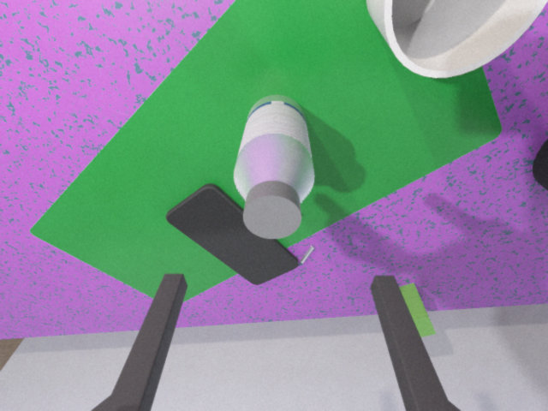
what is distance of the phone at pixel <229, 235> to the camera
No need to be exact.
approx. 31cm
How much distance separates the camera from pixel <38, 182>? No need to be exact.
approx. 28cm
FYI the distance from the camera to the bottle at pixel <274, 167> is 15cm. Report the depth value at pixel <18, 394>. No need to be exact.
approx. 63cm
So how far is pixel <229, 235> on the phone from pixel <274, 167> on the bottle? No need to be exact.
approx. 18cm
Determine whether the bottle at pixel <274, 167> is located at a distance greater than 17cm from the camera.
no
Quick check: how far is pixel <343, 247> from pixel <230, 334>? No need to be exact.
approx. 44cm
